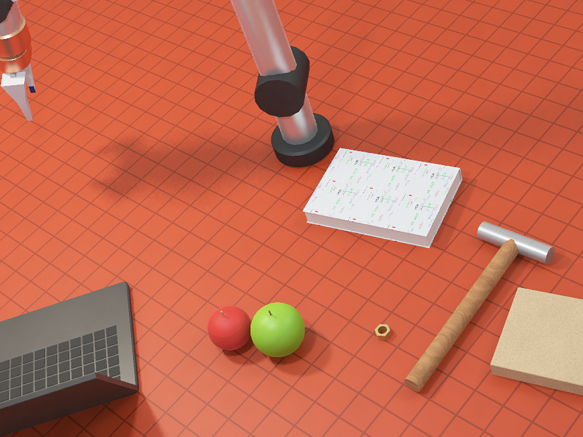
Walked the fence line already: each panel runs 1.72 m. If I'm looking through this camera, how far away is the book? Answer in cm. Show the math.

Actual span ≈ 21.0 cm
Edge pixels: (320, 182), (447, 208)
Span in the image = √((447 - 320)² + (208 - 182)²) = 130 px
Focal length ≈ 1010 px
Depth = focal length · actual span / span in the image = 1010 · 21.0 / 130 = 163.2 cm
